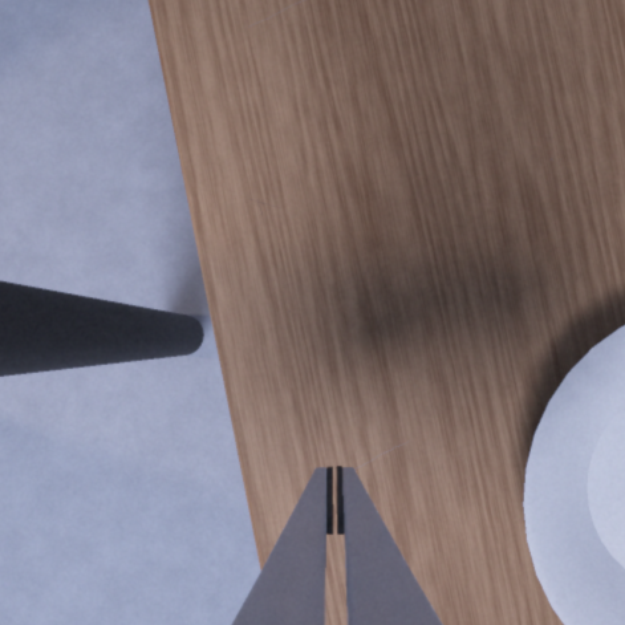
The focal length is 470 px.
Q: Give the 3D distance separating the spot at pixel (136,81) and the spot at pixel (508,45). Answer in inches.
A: Roughly 42.2 inches in a straight line.
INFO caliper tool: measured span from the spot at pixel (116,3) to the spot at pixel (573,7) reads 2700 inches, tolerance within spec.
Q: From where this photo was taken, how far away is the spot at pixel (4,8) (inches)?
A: It's 42.8 inches away.
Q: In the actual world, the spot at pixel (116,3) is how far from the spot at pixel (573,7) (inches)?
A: Roughly 46.4 inches. The 2700 inches figure must have the wrong number or unit.
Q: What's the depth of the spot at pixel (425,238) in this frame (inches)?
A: About 7.5 inches.
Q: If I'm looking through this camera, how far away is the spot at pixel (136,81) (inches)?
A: The spot at pixel (136,81) sits about 42.2 inches away.
